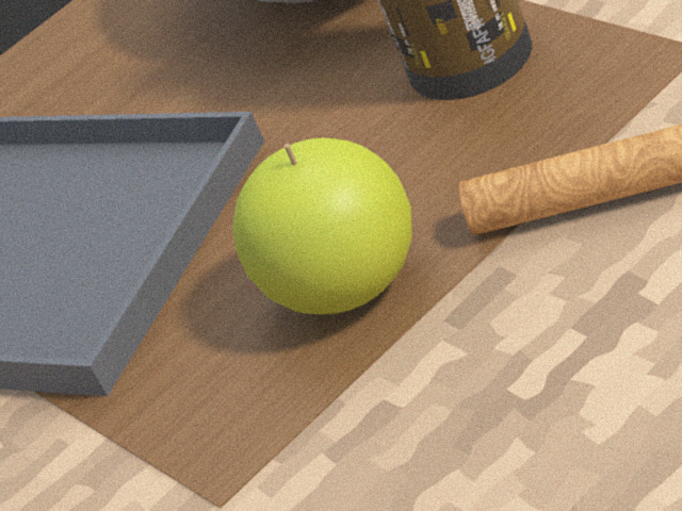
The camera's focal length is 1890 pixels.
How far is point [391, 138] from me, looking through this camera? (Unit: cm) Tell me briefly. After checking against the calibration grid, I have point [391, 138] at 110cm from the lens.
110cm, going by the figure you gave.
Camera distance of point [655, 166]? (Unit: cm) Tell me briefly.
96.6cm from the camera.
